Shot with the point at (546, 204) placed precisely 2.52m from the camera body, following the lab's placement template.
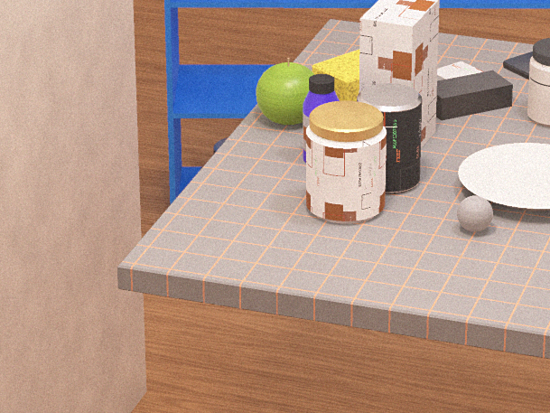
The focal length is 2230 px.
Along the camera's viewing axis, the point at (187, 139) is 4.24m out.
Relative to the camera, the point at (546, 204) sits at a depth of 2.52m.
